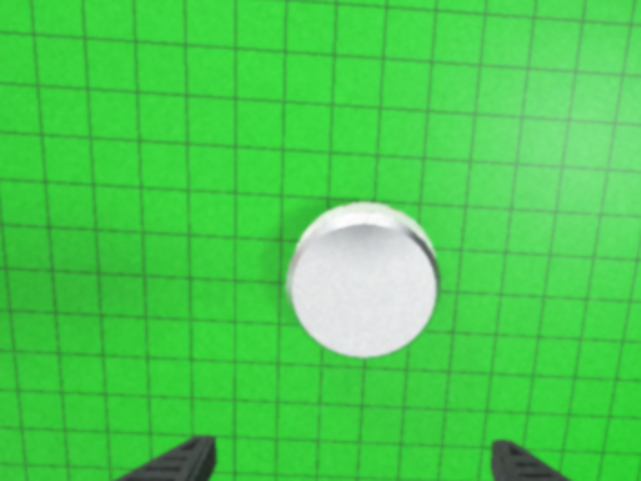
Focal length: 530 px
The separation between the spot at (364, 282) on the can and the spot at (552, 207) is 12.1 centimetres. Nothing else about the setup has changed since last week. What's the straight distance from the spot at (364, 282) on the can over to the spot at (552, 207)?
12.1 centimetres.
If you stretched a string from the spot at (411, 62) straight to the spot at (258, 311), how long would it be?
Approx. 17.3 centimetres.
